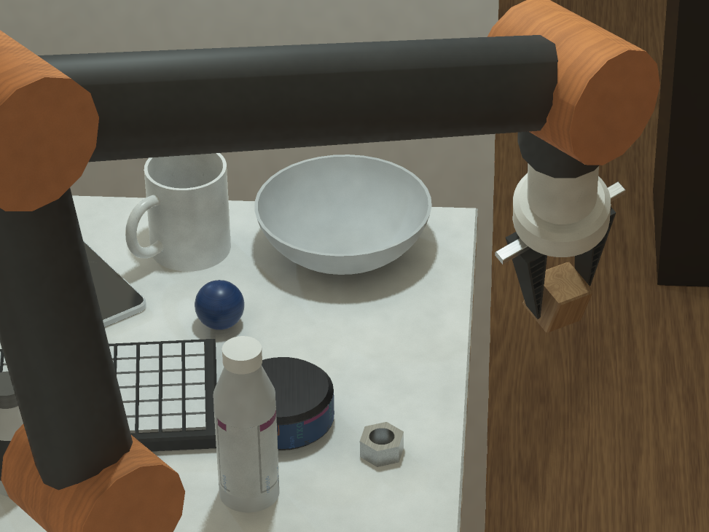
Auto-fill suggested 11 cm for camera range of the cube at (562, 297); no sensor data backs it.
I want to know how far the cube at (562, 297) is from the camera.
Approximately 187 cm
